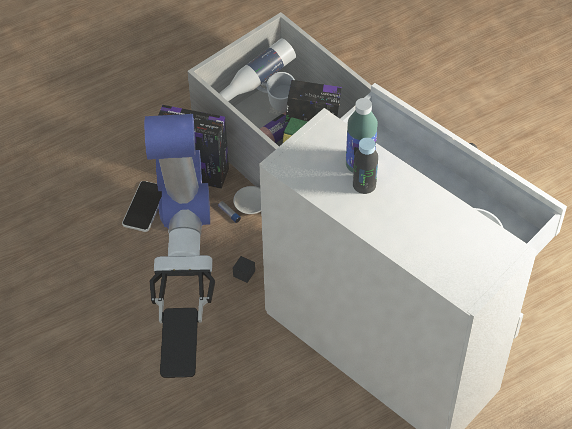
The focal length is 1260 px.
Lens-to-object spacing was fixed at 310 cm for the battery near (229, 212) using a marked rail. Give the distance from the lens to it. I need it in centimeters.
310 centimetres

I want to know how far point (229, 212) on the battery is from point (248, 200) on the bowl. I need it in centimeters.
7 centimetres

